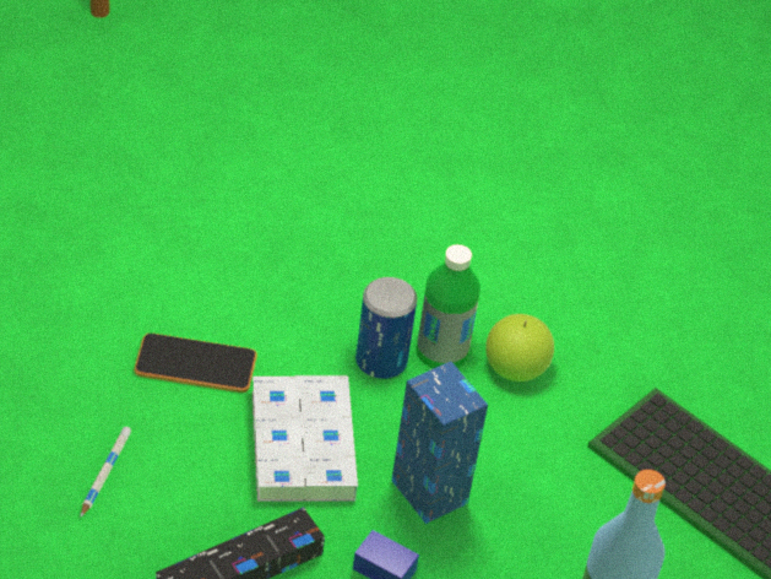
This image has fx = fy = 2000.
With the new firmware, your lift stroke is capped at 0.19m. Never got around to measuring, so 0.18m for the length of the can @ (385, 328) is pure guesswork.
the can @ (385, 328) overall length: 0.13m.
